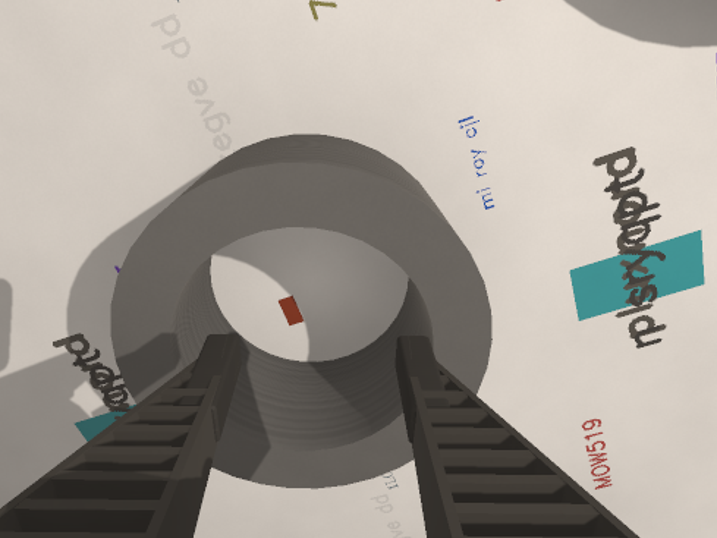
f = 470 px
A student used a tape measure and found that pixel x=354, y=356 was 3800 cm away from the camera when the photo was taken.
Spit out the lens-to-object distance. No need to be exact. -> 3800 cm can't be right. It looks like about 19 cm.
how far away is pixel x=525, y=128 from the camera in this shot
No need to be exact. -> Approximately 16 cm.
